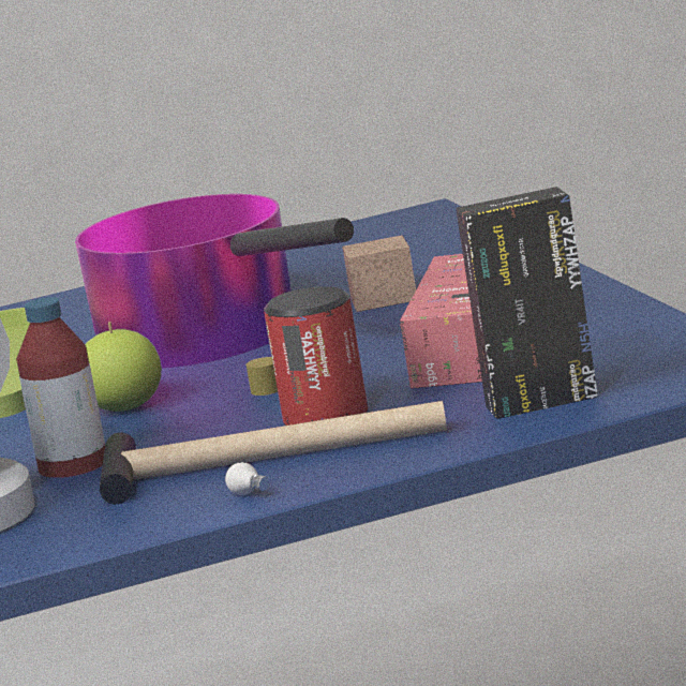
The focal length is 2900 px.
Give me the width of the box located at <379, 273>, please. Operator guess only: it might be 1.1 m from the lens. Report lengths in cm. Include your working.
Distance: about 279.6 cm
Endpoints: (347, 279), (411, 267)
Size in pixels = sqrt((411 - 347)^2 + (279 - 267)^2) = 65 px
Physical size = distance * size in pixels / focal length = 279.6 * 65 / 2900 = 6.3 cm
